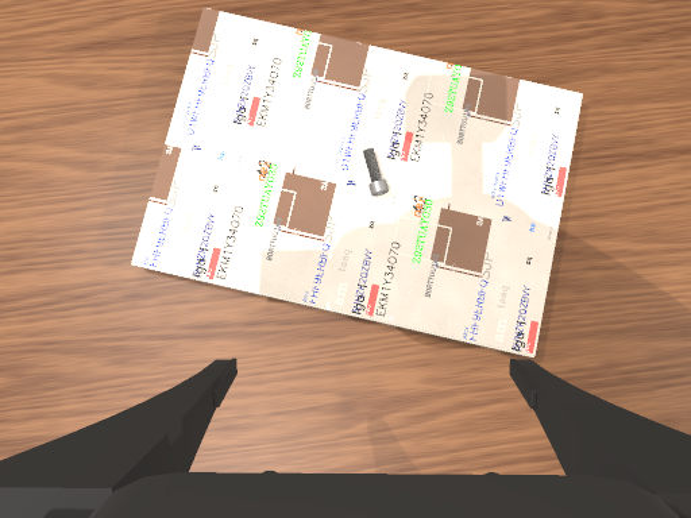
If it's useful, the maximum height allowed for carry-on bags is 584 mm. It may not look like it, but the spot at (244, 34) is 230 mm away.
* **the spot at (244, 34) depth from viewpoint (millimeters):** 230
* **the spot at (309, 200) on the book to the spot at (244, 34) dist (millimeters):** 76
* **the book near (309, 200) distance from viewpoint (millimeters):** 222
